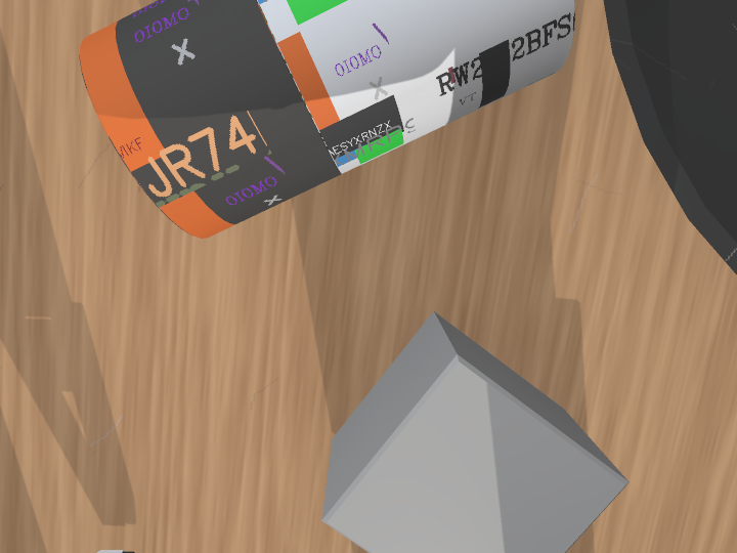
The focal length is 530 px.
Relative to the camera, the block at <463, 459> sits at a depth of 8 cm.
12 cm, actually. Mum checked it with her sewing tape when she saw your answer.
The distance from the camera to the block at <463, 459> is 12 cm.
